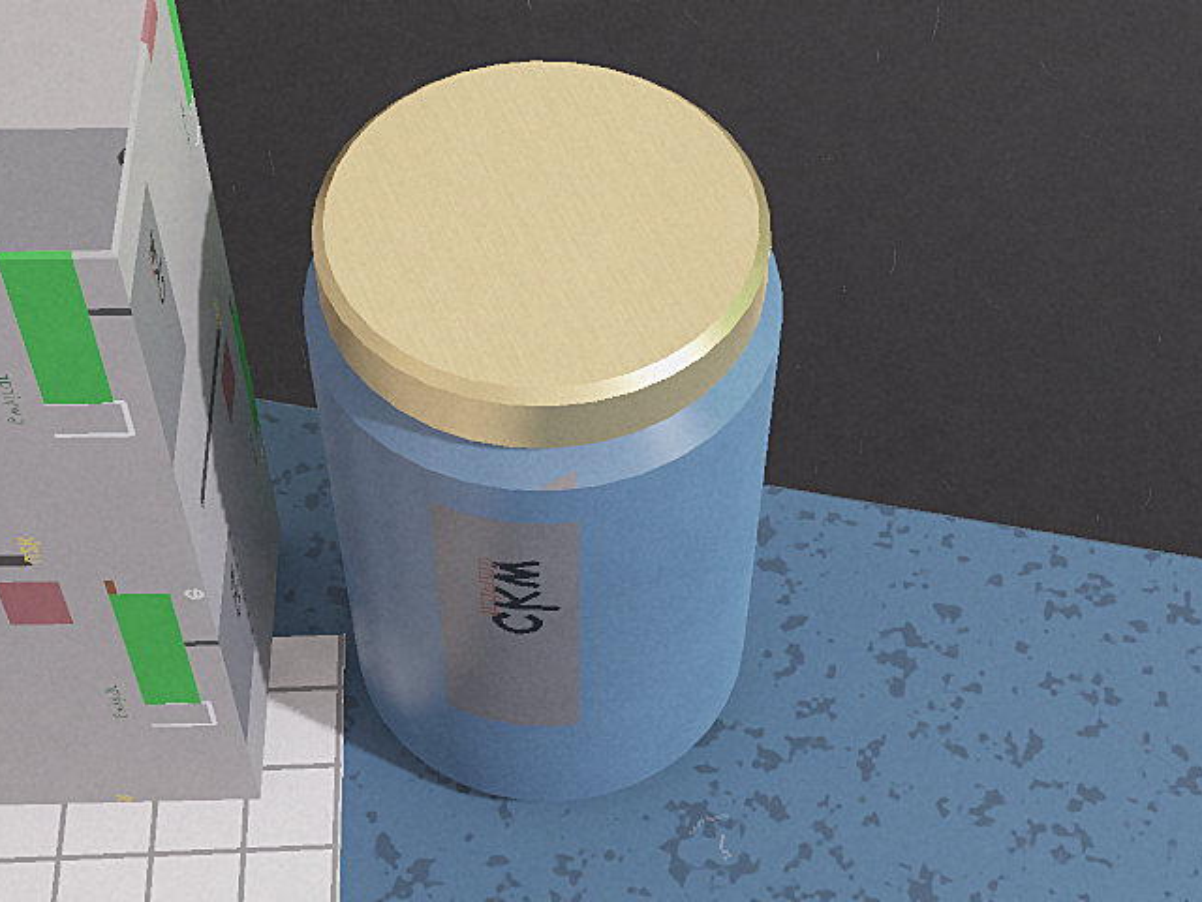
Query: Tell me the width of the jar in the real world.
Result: 7.7 centimeters
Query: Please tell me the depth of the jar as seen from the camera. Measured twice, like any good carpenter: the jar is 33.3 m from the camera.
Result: That 33.3 m doesn't fit this picture. I'd estimate 33.3 centimeters.
